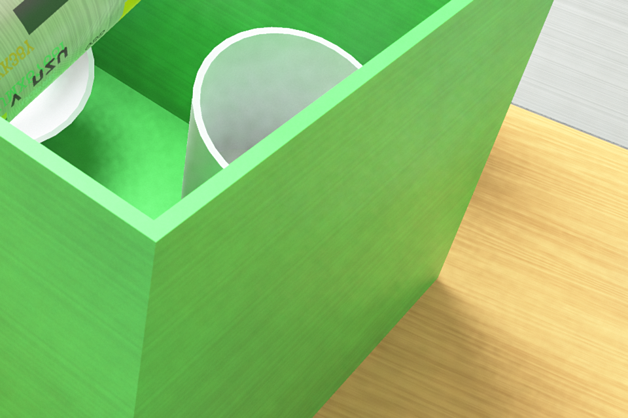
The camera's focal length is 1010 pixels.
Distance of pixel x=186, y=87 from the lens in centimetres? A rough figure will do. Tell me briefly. In camera coordinates, pixel x=186, y=87 has a depth of 58 centimeters.
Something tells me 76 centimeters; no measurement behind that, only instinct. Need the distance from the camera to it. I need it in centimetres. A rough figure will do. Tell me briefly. The distance from the camera to pixel x=186, y=87 is 58 centimeters.
